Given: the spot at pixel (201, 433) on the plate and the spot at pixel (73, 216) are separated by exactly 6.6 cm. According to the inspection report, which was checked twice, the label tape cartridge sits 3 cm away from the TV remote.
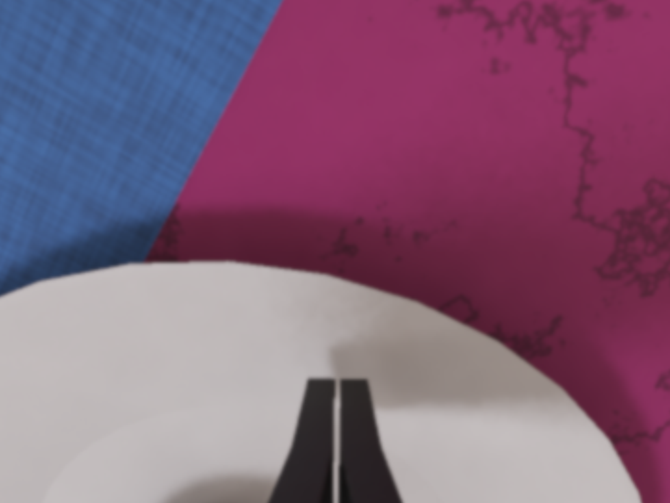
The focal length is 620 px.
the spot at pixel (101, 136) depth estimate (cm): 14.1
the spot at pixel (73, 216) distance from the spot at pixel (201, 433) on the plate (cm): 6.6
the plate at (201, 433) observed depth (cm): 16.9
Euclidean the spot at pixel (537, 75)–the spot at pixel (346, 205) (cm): 4.9
